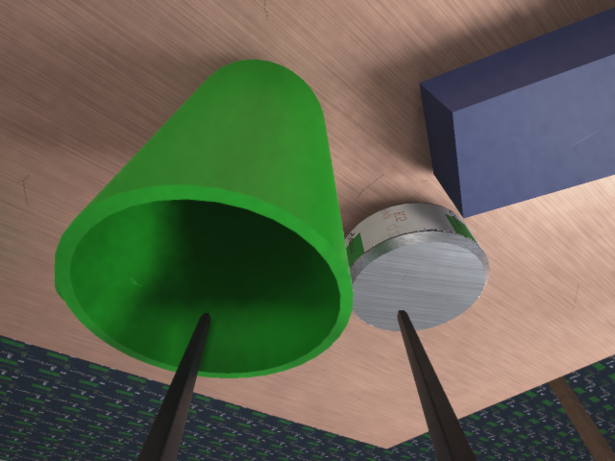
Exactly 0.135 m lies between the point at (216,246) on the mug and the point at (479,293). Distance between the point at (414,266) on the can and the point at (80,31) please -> about 0.168 m
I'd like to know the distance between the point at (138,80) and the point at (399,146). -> about 0.115 m
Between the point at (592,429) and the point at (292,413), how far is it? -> about 1.431 m
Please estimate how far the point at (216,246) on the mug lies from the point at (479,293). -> 0.135 m
